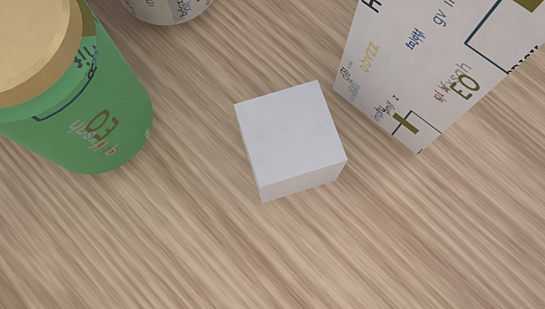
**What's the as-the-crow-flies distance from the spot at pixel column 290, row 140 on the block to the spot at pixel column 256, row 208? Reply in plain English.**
5.6 cm or so.

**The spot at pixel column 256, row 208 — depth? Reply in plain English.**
I'd say 25.4 cm.

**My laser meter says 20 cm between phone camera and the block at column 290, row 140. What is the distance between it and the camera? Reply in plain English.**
It's 20 cm, as stated.

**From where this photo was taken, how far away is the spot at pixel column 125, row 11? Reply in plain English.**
26.7 cm.

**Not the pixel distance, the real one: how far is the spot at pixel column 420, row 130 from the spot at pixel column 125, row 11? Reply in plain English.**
I get 18.6 cm.

